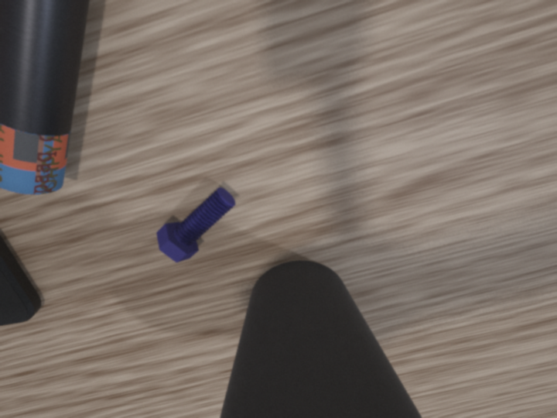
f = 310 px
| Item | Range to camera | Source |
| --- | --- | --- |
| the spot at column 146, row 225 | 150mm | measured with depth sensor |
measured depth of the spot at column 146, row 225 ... 150mm
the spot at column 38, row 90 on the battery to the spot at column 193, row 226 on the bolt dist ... 72mm
